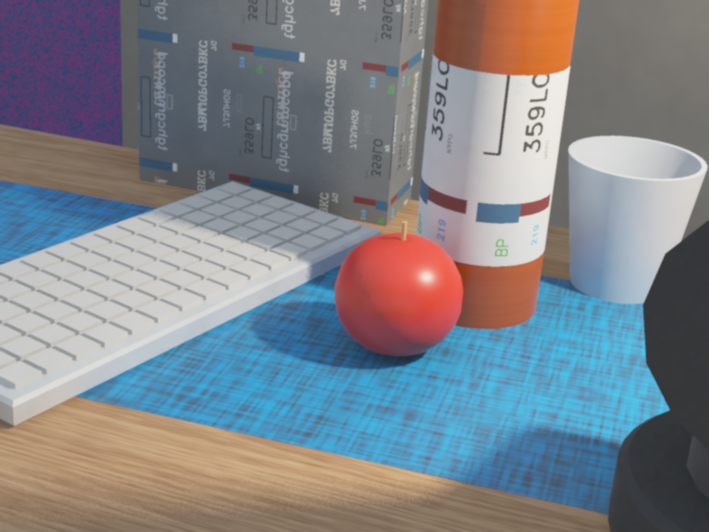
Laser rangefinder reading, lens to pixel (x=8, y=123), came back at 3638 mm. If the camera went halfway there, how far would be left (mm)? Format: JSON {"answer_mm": 1819}
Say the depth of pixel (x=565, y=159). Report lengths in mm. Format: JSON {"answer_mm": 1401}
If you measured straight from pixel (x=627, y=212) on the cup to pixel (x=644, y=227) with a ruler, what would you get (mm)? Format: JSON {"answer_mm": 17}
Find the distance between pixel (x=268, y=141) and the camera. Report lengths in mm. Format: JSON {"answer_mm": 995}
